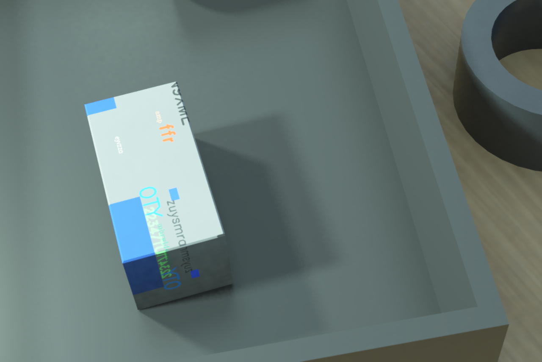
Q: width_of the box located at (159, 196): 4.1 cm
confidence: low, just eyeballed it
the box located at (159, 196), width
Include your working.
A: Depth ~ 51.0 cm
Edge pixels: (109, 207), (208, 182)
Apparent size = sqrt((208 - 109)**2 + (207 - 182)**2) = 102 px
Focal length ~ 1020 px
Physical size = depth * apparent size / focal length = 51.0 * 102 / 1020 = 5.1 cm
